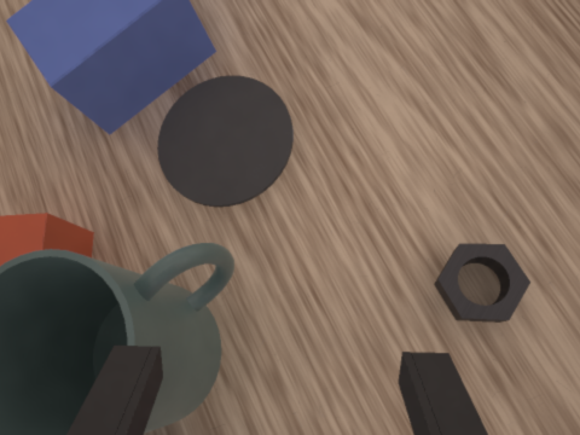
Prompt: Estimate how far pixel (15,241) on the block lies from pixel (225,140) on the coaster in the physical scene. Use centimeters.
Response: About 13.6 centimeters.

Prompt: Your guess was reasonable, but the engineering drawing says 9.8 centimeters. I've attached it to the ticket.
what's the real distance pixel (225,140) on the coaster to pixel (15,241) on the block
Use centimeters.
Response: 9.8 centimeters.

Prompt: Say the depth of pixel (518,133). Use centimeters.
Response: About 20.7 centimeters.

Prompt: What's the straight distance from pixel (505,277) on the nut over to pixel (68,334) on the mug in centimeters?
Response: About 17.1 centimeters.

